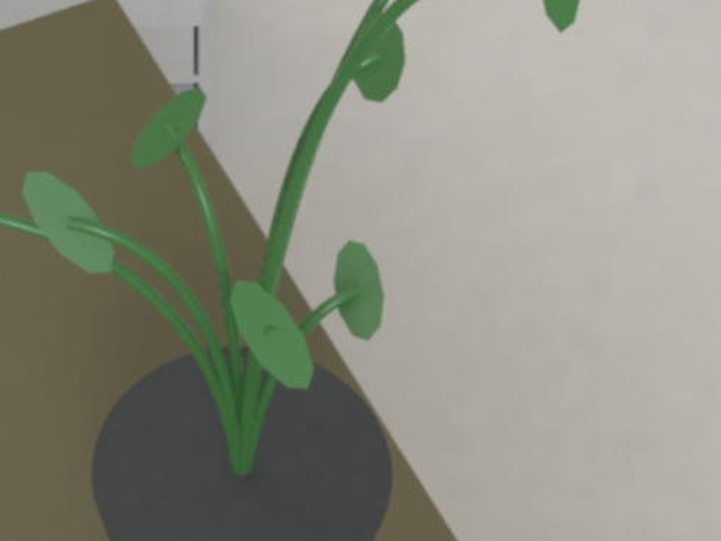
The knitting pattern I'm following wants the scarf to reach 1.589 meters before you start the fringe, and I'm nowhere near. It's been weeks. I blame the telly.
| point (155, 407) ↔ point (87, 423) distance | 0.109 meters |
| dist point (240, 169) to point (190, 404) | 1.401 meters |
